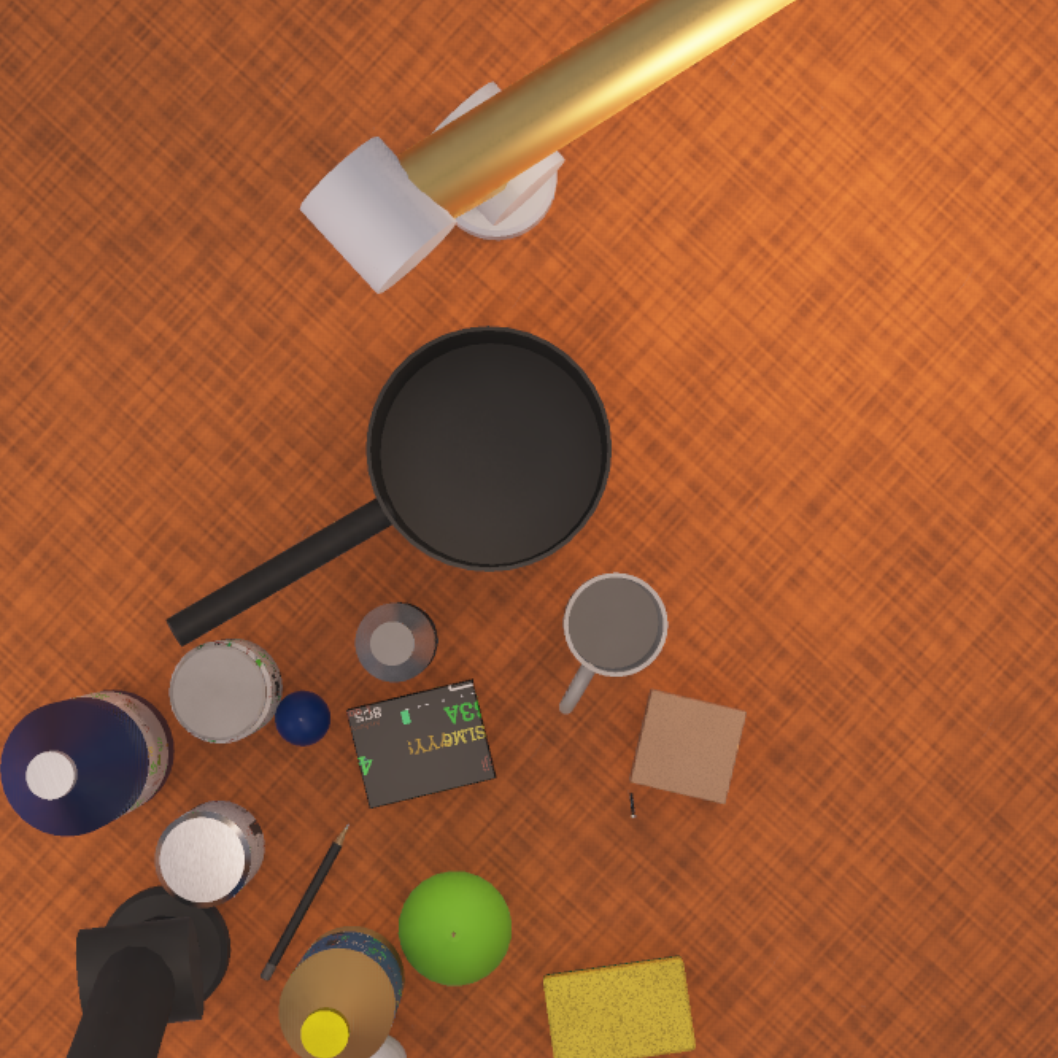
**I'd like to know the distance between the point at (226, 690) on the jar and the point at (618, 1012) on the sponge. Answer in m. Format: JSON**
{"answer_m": 0.37}

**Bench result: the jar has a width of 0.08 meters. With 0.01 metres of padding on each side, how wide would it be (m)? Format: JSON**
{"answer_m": 0.1}

